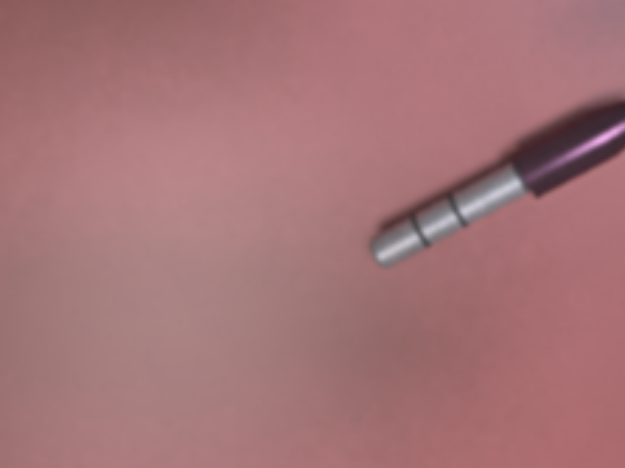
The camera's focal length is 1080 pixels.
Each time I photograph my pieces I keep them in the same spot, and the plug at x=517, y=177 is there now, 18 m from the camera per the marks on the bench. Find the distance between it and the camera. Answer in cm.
18 m can't be right. It looks like about 18.4 centimetres.
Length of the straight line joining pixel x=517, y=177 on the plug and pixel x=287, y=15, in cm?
4.9 centimetres
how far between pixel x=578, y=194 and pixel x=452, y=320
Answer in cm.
3.3 centimetres
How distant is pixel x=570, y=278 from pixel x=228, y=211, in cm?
6.4 centimetres
